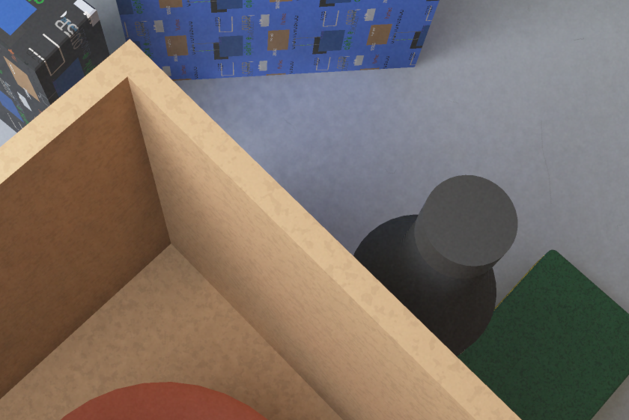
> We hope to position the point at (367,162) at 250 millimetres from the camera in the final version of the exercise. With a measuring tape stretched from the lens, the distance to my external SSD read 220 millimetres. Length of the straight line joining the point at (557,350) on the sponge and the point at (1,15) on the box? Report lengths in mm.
314 millimetres
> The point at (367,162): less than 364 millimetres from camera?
no
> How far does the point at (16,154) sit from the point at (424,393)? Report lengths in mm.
157 millimetres
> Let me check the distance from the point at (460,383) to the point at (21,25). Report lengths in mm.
228 millimetres
